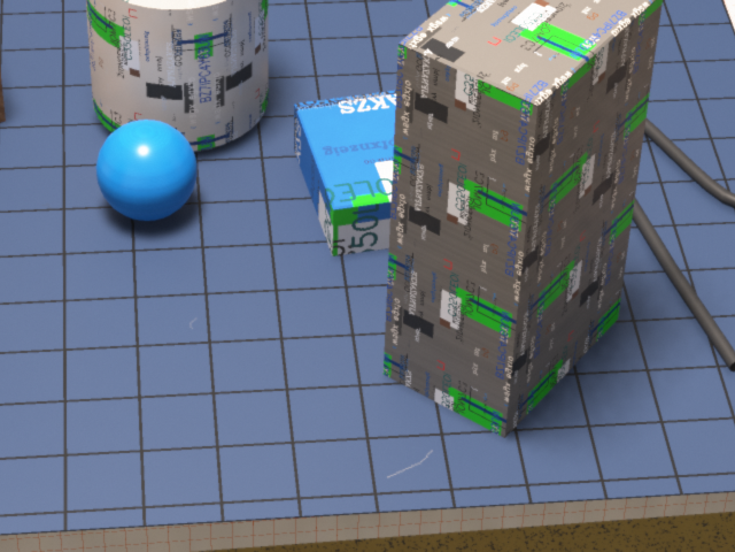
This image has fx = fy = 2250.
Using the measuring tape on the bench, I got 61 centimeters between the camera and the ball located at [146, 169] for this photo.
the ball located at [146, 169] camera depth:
61 centimeters.
